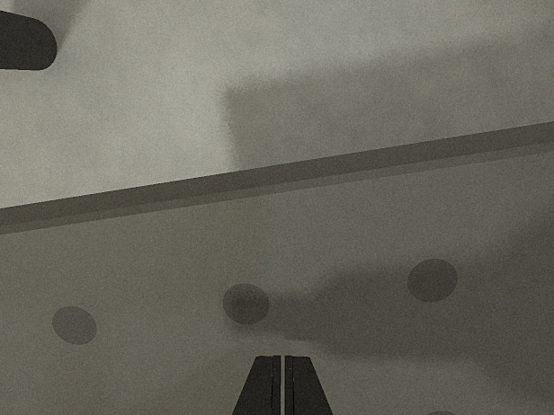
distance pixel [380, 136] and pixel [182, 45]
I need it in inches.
15.9 inches

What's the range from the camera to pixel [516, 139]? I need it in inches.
4.3 inches

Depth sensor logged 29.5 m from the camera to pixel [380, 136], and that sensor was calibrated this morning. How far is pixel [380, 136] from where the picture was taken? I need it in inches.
It looks closer to 29.5 inches, so I'd double-check that 29.5 m.

